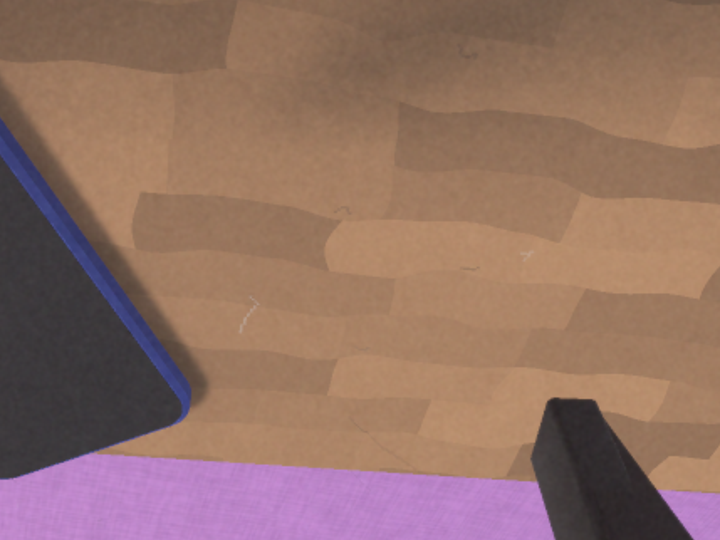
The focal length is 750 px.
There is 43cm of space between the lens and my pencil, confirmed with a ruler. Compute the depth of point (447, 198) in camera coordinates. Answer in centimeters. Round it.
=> The depth at point (447, 198) is 19cm.
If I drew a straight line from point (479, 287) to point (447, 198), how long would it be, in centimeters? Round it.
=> The distance from point (479, 287) to point (447, 198) is 3cm.
